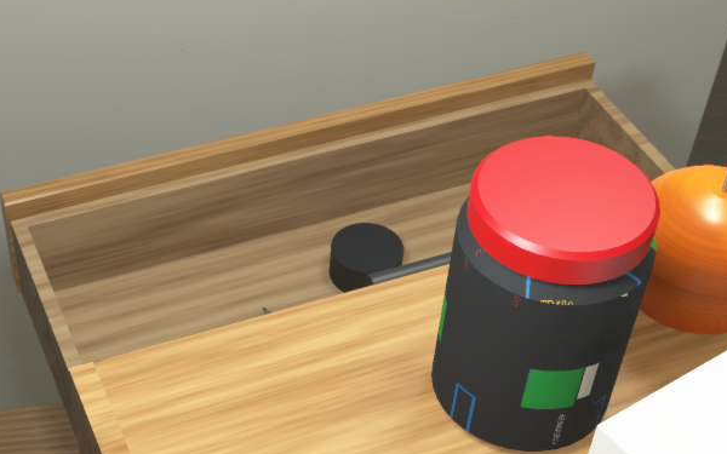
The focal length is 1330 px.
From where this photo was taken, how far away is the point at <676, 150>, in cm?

roughly 136.1 cm

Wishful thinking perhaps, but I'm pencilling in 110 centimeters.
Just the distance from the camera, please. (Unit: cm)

roughly 136.1 cm

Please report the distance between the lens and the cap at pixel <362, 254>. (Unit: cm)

roughly 79.4 cm

